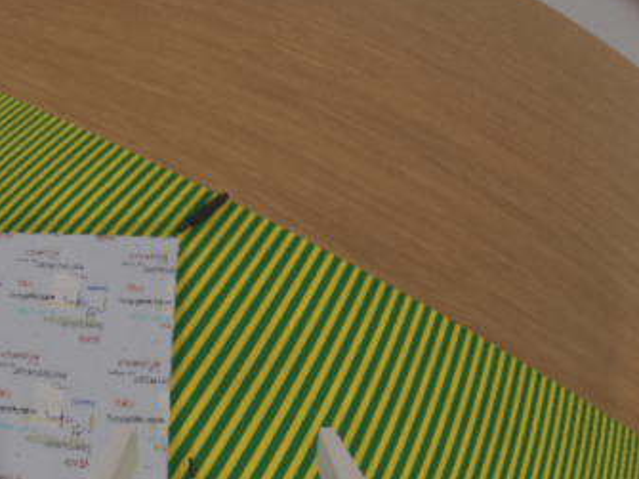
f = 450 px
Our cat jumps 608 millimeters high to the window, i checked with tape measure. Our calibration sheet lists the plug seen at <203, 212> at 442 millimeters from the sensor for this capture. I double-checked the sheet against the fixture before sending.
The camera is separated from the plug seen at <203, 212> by 442 millimeters.
